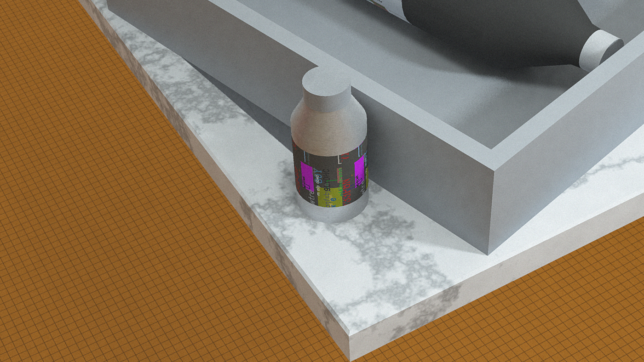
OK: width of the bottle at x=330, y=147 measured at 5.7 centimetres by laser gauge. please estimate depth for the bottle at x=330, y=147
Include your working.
Physical span ≈ 5.7 cm (as stated)
Edges: (292, 145), (367, 142)
Span in the image = √((367 − 292)² + (145 − 142)²) = 75 px
Focal length ≈ 1180 px
Depth = focal length × physical span ÷ span in the image = 1180 × 5.7 ÷ 75 = 89.7 cm
